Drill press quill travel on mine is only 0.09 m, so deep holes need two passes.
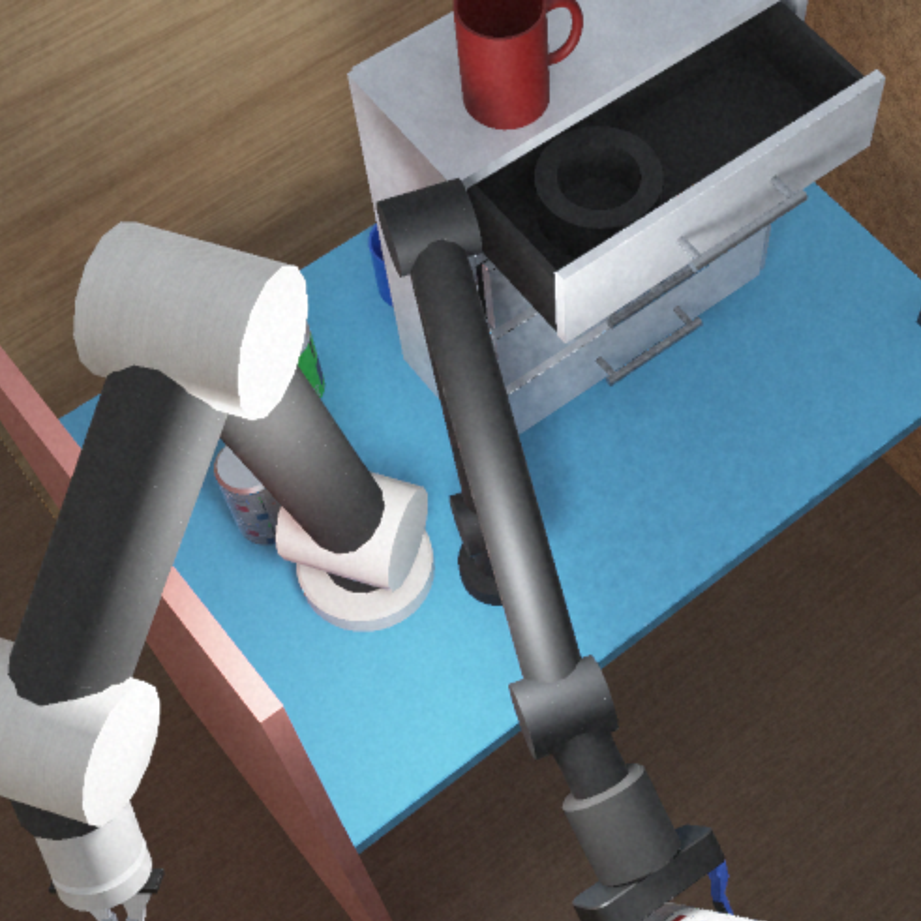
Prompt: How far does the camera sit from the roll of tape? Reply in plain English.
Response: It's about 1.44 m away.

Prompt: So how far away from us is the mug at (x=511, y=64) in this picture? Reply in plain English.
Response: The camera is 1.27 m from the mug at (x=511, y=64).

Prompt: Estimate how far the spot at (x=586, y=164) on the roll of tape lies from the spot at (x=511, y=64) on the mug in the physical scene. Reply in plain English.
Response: roughly 0.18 m

